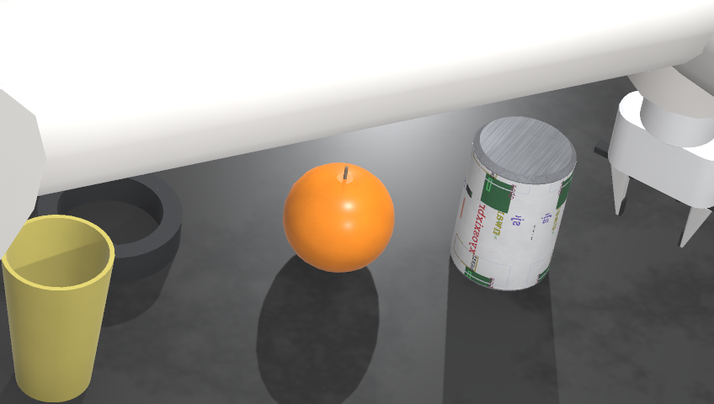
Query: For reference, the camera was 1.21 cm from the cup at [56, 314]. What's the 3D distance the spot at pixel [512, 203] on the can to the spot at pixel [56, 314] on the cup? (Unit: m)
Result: around 0.34 m
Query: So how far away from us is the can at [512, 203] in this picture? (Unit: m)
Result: around 1.35 m
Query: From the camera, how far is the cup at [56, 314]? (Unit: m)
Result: About 1.21 m, going by the photo. Is 1.21 cm a typo?
